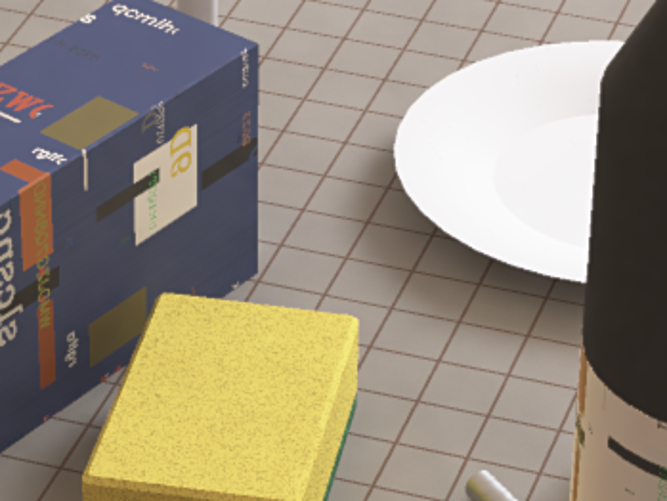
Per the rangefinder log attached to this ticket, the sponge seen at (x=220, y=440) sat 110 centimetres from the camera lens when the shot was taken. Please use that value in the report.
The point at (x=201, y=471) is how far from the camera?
~108.6 centimetres
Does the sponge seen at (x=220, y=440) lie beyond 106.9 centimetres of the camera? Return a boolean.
true
